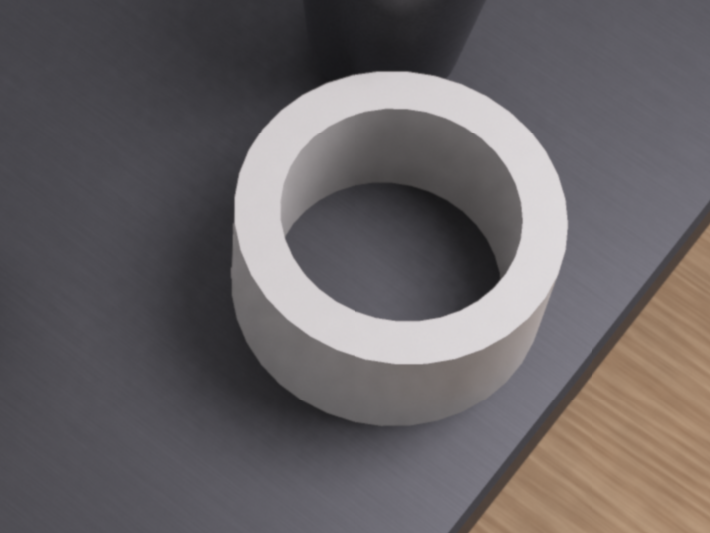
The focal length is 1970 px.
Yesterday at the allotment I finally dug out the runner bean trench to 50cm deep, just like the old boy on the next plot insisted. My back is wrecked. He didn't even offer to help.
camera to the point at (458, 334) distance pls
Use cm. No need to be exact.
Depth: 59cm.
